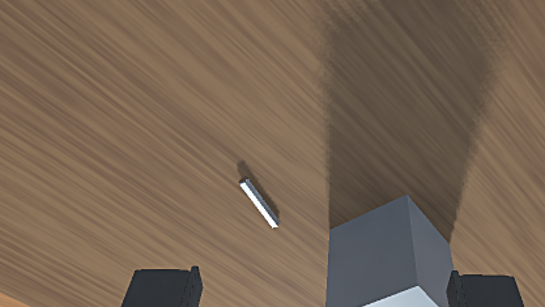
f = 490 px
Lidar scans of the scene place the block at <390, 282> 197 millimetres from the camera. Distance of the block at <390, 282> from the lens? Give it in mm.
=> 197 millimetres.
